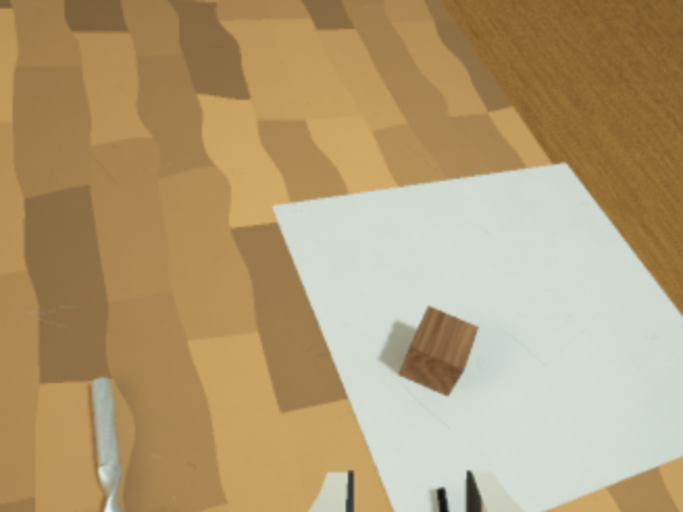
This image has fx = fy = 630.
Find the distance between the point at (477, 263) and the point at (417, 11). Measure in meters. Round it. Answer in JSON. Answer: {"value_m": 0.37}
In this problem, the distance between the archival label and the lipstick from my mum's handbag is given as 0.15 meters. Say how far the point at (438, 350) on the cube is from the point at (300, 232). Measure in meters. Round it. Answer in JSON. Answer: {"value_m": 0.15}
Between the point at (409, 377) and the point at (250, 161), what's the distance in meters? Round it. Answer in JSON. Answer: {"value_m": 0.23}
